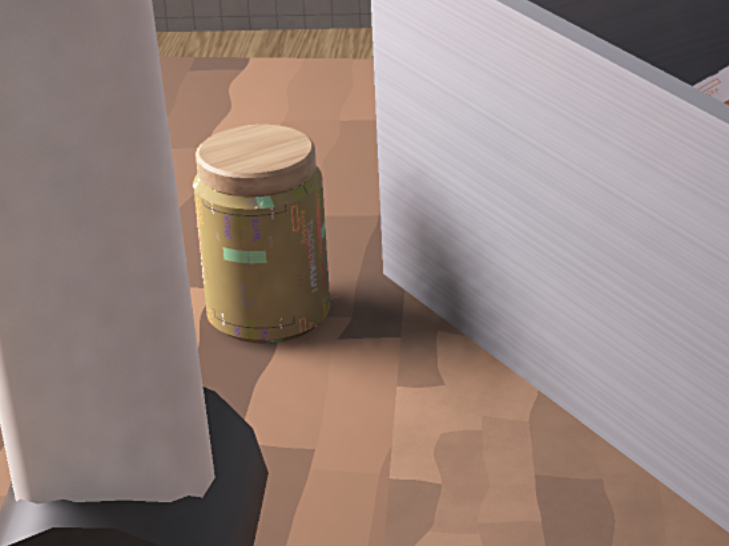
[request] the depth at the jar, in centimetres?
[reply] Around 117.5 cm.
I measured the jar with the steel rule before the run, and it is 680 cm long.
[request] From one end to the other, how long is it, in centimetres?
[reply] About 12.7 cm, going by the photo. Is 680 cm a typo?
